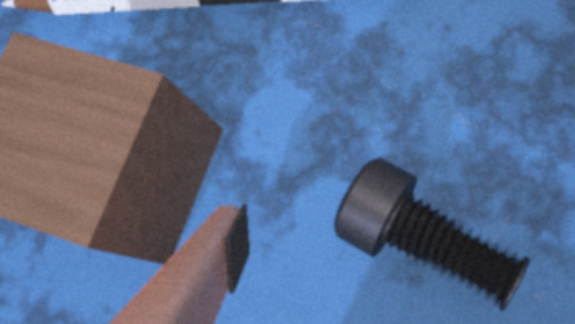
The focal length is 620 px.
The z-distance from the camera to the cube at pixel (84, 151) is 0.16 metres.
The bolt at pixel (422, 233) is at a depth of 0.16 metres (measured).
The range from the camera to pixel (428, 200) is 0.18 metres.
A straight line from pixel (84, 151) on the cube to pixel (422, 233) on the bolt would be 0.09 metres long.
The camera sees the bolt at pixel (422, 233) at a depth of 0.16 metres.
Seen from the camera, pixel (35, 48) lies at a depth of 0.17 metres.
